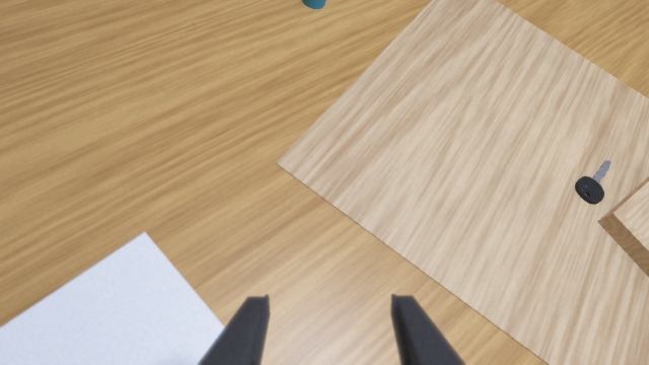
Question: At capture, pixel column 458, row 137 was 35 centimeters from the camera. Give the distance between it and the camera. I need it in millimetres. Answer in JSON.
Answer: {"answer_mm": 350}

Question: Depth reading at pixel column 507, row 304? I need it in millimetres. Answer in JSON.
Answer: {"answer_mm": 290}

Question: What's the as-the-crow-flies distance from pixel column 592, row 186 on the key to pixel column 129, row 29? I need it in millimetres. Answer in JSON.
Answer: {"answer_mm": 366}

